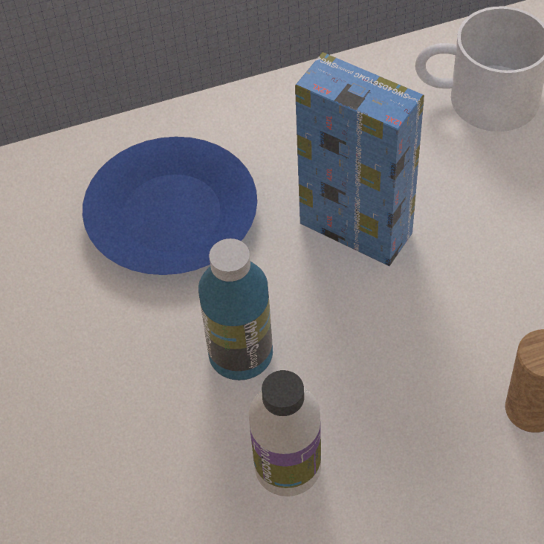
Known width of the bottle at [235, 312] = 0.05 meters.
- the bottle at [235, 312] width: 0.05 meters.
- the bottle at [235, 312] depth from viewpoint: 0.91 meters.
